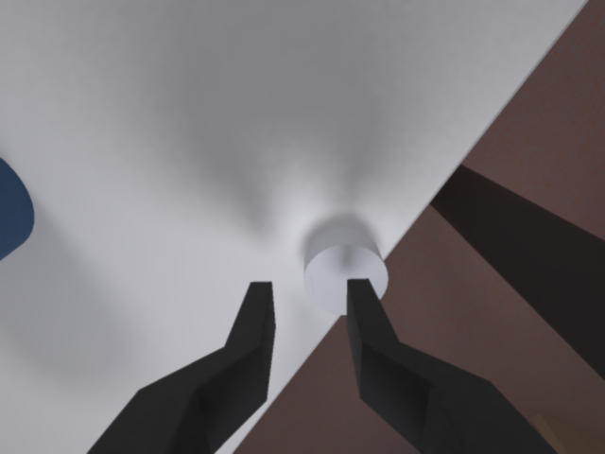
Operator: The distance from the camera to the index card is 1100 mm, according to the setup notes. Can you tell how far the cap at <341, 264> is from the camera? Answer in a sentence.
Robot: The cap at <341, 264> has a depth from the camera of 129 mm.
